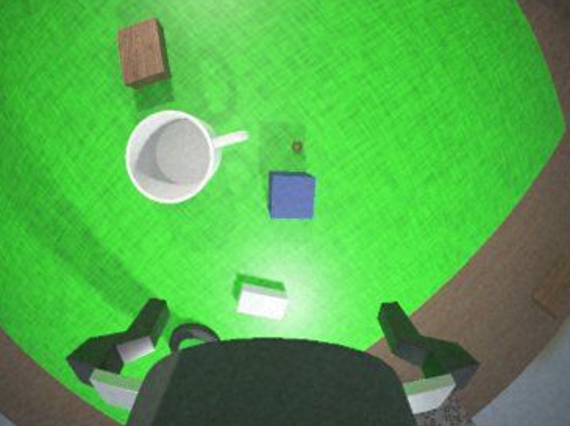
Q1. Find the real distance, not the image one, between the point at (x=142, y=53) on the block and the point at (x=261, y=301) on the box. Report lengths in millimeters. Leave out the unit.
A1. 366

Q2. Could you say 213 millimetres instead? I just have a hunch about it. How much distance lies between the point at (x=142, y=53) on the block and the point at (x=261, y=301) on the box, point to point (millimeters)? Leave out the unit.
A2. 366

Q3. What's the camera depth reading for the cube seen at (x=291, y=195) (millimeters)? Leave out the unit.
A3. 315

